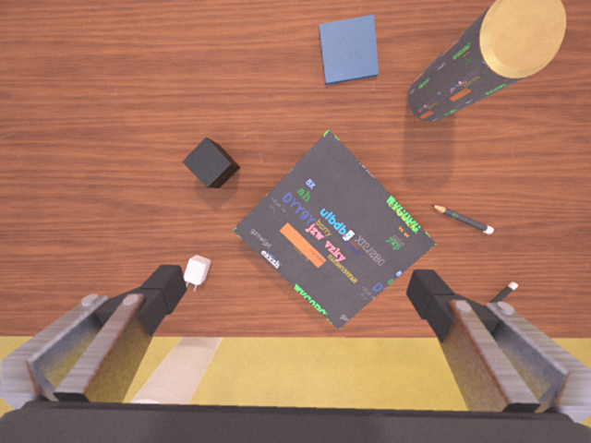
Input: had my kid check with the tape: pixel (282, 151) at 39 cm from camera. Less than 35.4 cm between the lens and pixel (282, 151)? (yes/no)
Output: no
